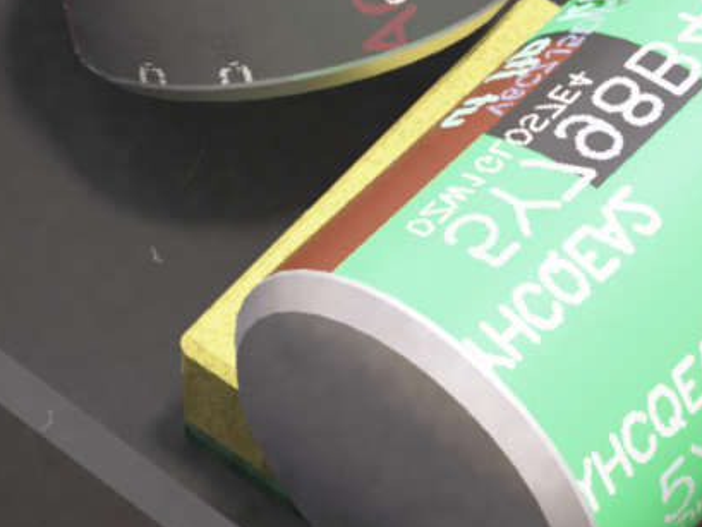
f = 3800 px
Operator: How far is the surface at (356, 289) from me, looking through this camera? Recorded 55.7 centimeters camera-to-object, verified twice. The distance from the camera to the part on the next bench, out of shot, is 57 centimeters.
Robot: 55.7 centimeters
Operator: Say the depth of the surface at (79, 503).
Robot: about 58.8 centimeters
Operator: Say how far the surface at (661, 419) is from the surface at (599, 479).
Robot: about 1.5 centimeters
